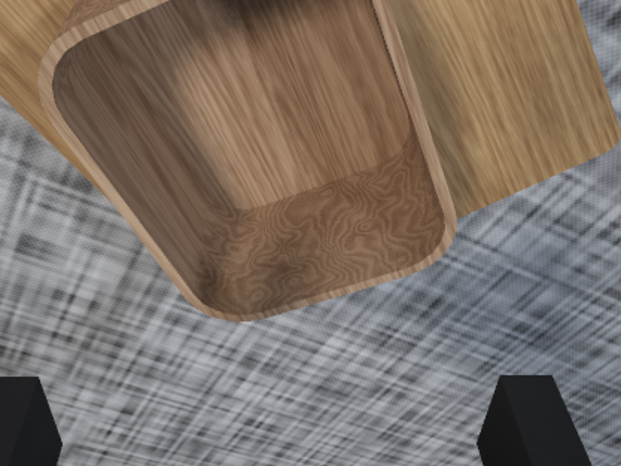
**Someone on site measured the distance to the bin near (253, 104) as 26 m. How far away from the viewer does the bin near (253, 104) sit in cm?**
I think there's been a mix-up: it looks like 25.7 centimetres, not 26 m.

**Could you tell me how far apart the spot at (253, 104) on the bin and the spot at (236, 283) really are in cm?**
~7.4 centimetres.

